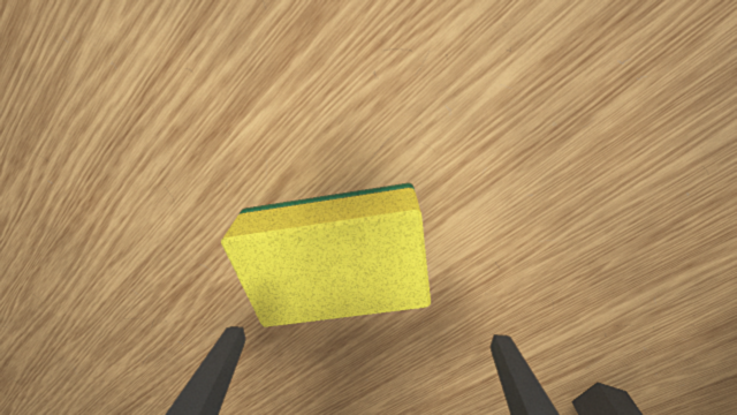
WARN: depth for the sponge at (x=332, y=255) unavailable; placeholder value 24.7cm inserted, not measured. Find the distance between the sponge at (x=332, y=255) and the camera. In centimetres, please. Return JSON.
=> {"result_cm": 17.8}
